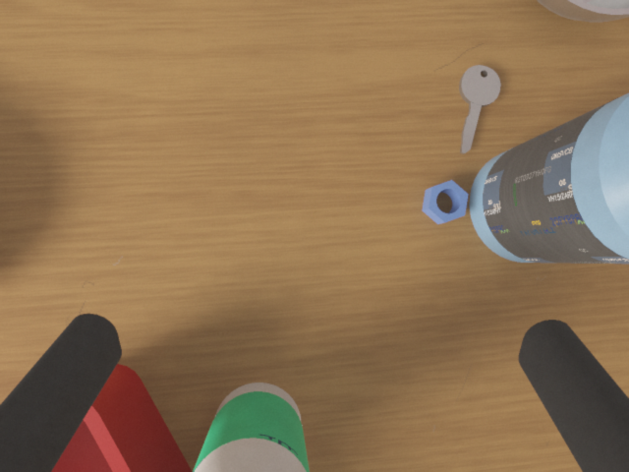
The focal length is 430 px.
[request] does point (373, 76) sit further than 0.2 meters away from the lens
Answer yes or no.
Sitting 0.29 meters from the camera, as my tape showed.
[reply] yes
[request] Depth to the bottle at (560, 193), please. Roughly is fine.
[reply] 0.2 meters
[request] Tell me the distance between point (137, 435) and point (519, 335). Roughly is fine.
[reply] 0.24 meters
